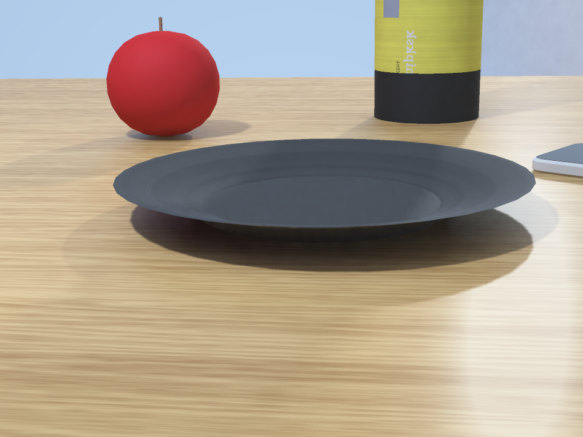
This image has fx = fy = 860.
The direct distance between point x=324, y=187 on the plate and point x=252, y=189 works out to 0.038 meters.
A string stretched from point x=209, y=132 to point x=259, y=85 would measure 0.337 meters.
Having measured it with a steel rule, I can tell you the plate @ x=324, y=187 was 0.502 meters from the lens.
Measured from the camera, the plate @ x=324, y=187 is 0.502 meters away.
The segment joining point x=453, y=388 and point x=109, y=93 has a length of 0.503 meters.
